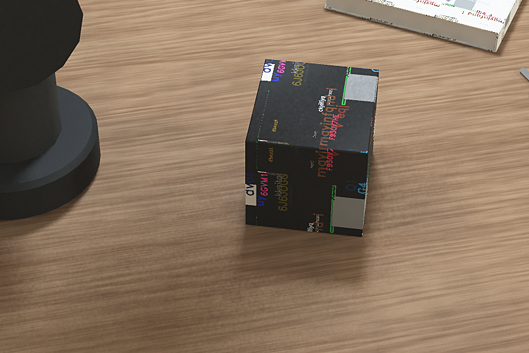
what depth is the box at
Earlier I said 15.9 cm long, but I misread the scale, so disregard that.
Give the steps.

True size ≈ 12.2 cm
Opposite edges: (300, 229), (317, 64)
Size in pixels = √((317 - 300)² + (229 - 64)²) = 166 px
Focal length ≈ 1270 px
Depth = focal length × true size / size in pixels = 1270 × 12.2 / 166 = 93.3 cm
